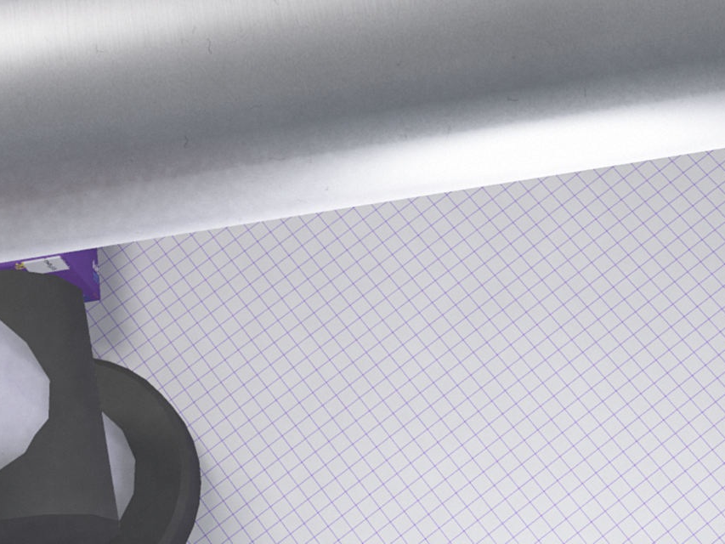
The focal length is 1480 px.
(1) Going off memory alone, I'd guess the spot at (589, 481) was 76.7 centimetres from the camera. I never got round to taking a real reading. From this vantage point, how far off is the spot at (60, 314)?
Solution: 66.7 centimetres.
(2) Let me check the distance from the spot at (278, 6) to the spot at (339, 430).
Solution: 45.7 centimetres.
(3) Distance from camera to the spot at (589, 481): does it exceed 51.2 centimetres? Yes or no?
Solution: Yes.
